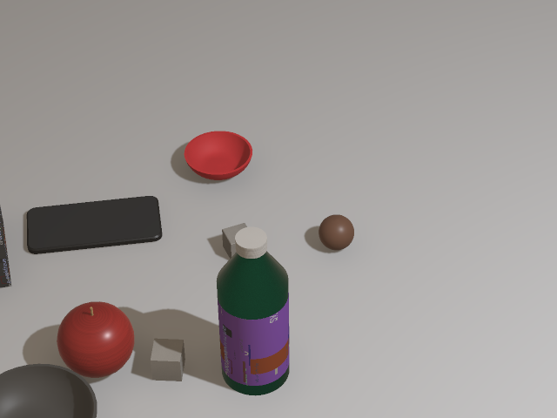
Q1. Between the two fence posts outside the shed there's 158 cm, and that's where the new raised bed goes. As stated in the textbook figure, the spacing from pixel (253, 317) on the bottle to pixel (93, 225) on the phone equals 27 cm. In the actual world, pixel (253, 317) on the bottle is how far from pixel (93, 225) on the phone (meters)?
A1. 0.27 m

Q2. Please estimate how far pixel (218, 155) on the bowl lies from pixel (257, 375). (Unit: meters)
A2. 0.31 m

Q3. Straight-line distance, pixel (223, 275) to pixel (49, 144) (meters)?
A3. 0.38 m

